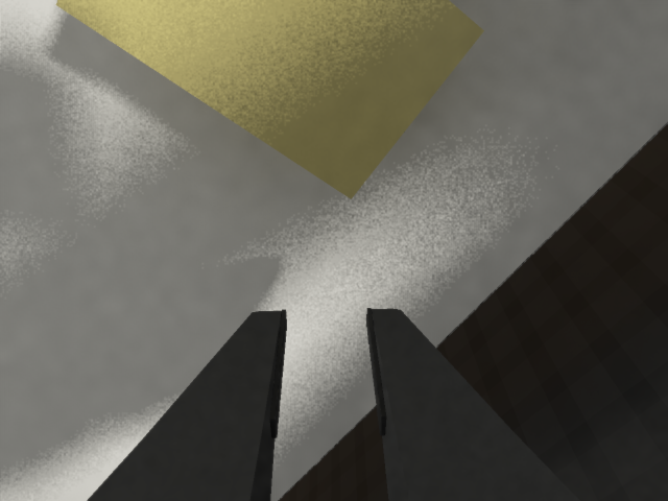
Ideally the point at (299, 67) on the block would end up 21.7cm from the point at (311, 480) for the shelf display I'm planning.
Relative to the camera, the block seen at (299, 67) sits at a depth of 9.1cm.
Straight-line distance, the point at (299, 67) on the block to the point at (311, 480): 27.5cm.
